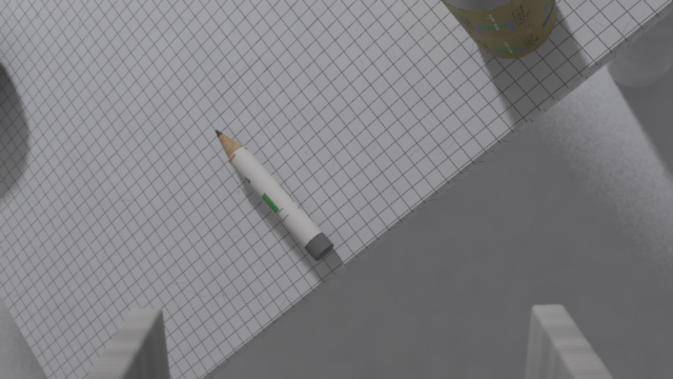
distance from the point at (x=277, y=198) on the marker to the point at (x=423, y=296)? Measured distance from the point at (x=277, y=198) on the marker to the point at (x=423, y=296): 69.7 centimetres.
69.7 centimetres
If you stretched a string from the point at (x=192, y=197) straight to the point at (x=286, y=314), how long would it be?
11.6 centimetres
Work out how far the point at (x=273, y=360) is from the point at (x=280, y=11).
88 centimetres
